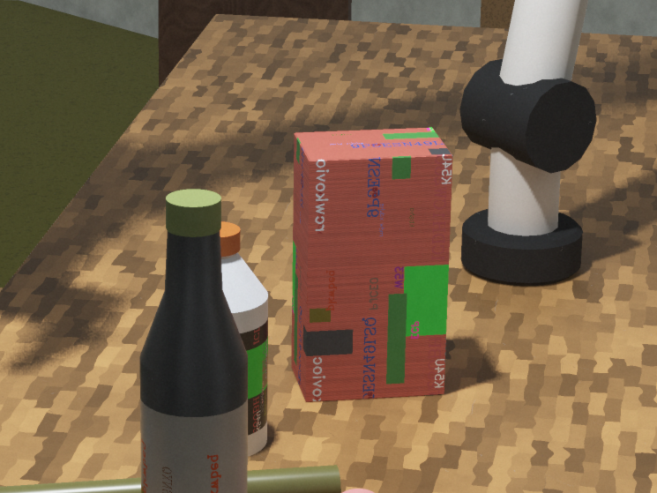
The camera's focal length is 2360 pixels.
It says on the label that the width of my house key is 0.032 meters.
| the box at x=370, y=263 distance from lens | 1.6 meters |
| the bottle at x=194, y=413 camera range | 1.3 meters |
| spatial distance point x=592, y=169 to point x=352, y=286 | 0.6 meters |
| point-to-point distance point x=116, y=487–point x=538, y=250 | 0.5 meters |
